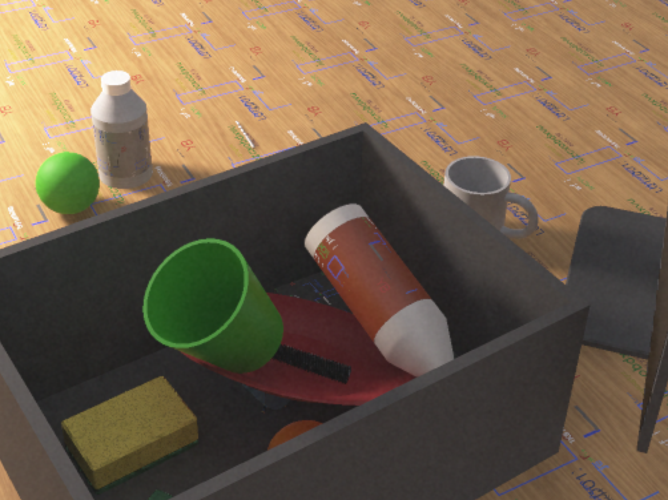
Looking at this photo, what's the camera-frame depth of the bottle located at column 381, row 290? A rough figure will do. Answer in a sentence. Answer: Along the camera's viewing axis, the bottle located at column 381, row 290 is 89 centimeters out.
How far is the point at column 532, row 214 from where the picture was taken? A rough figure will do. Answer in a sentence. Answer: The point at column 532, row 214 sits 112 centimeters from the camera.
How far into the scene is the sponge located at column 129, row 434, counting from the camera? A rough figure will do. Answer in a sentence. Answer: The camera depth at the sponge located at column 129, row 434 is 91 centimeters.
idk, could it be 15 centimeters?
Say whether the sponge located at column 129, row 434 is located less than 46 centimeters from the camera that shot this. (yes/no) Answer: No
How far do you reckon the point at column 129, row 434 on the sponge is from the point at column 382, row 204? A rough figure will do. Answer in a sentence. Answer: From the point at column 129, row 434 on the sponge to the point at column 382, row 204 it is 31 centimeters.
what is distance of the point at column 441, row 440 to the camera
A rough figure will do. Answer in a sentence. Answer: The camera depth at the point at column 441, row 440 is 83 centimeters.
